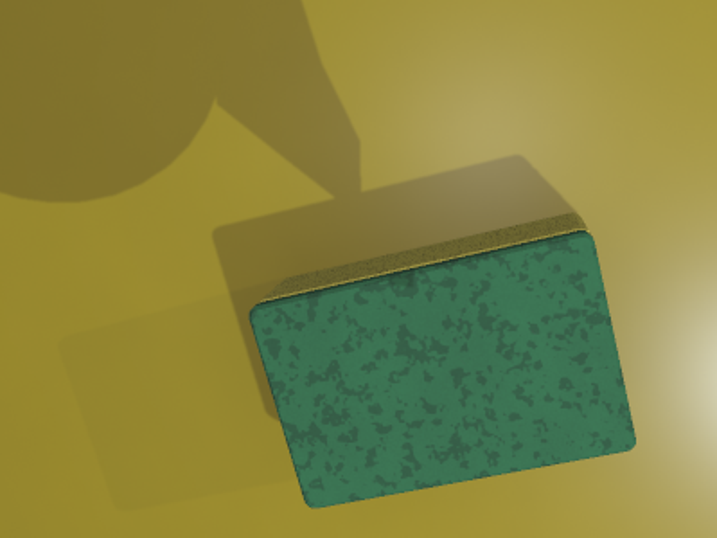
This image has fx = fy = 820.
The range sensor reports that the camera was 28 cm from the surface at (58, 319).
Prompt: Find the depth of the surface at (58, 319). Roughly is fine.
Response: From what you told me, 28 cm.

